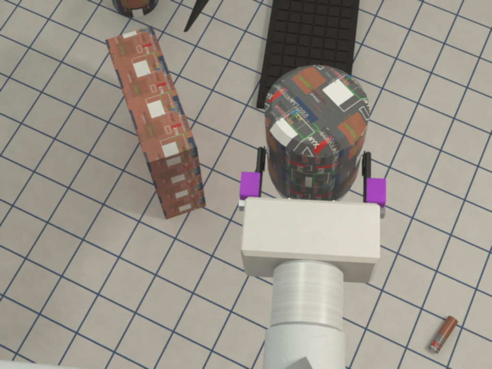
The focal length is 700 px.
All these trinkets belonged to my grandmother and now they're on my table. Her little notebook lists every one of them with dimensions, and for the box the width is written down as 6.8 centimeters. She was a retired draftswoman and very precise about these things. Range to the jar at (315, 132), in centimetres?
61.6 centimeters
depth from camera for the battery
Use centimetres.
105.1 centimeters
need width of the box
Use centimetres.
6.8 centimeters
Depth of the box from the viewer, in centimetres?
92.4 centimeters
